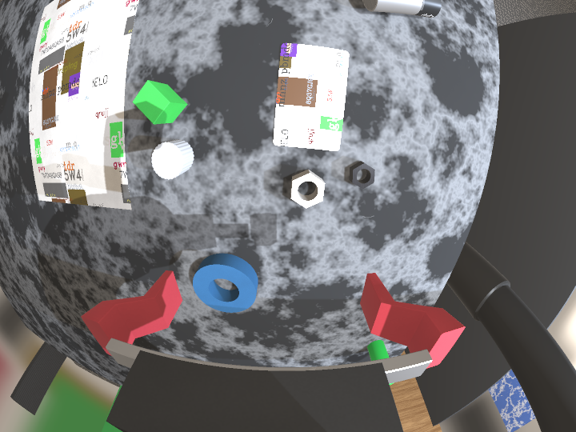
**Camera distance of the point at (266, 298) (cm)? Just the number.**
23.9

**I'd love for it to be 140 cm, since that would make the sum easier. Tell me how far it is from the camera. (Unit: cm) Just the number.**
23.9

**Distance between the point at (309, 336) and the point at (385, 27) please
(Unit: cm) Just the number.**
35.4

